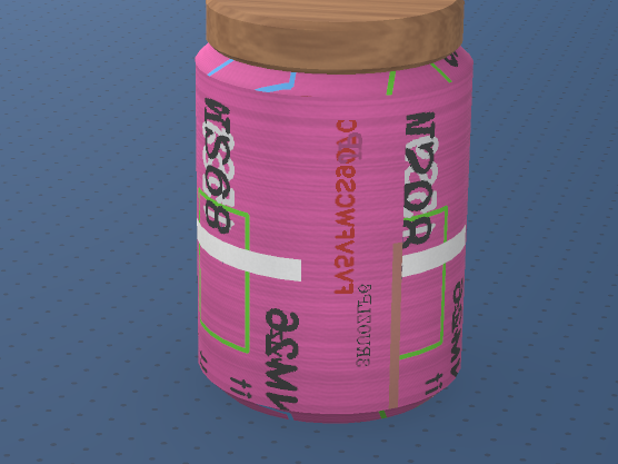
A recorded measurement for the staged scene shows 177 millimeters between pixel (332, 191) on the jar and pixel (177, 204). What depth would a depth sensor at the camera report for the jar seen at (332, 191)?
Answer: It's 408 millimeters away.
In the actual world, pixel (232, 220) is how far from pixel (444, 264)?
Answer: 51 millimeters
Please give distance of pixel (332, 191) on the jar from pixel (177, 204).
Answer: That's given as 177 millimeters.
